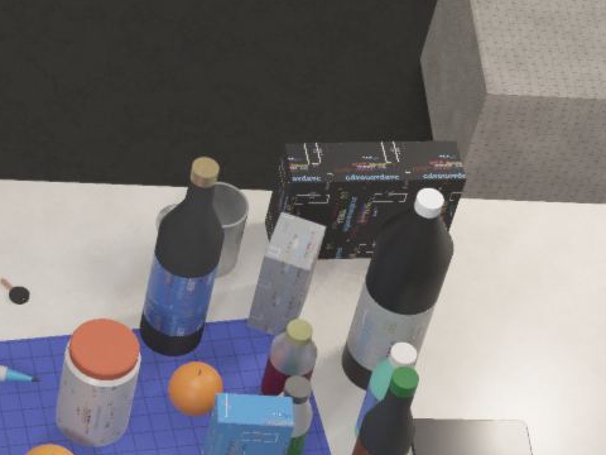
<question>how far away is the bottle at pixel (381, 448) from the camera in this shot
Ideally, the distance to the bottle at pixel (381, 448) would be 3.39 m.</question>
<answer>~2.79 m.</answer>
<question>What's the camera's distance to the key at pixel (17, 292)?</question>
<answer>~3.01 m.</answer>
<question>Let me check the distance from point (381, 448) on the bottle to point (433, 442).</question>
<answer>~0.19 m.</answer>
